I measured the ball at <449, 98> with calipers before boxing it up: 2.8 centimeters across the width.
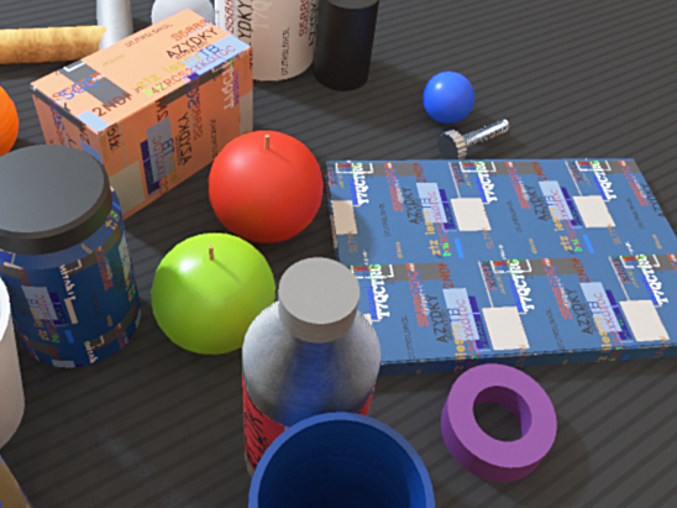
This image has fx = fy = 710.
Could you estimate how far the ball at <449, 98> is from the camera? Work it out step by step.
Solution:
True size = 2.8 cm (as stated)
Edge pixels: (430, 115), (466, 80)
Size in pixels = sqrt((466 - 430)**2 + (115 - 80)**2) = 50 px
Depth = focal length * true size / size in pixels = 710 * 2.8 / 50 = 39.8 cm
